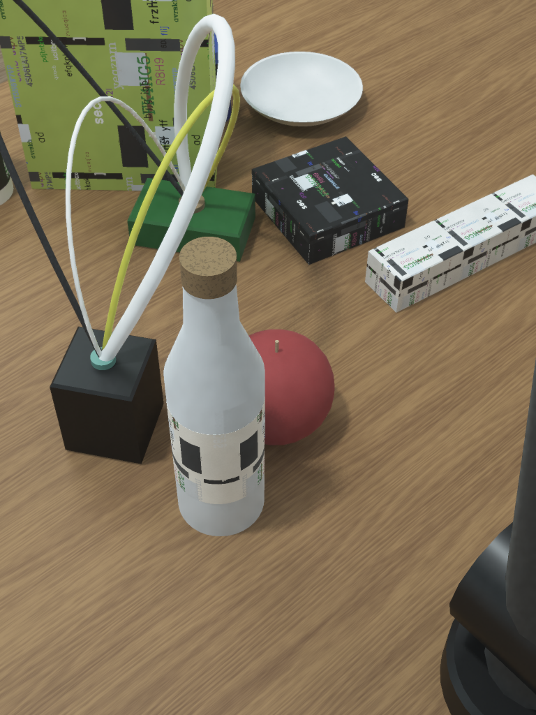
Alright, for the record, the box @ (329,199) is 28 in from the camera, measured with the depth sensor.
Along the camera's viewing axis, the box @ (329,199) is 28 in out.
